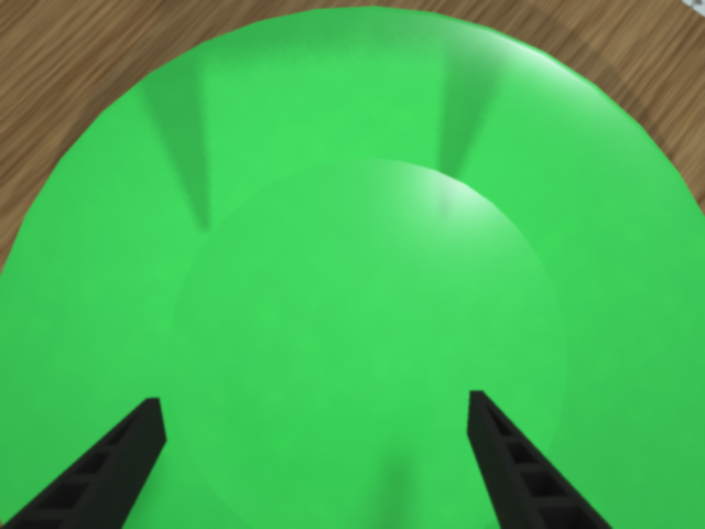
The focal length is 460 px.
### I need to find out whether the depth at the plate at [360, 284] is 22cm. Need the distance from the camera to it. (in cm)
18.2 centimetres

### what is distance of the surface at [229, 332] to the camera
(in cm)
17.8 centimetres

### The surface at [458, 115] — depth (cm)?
18.7 centimetres

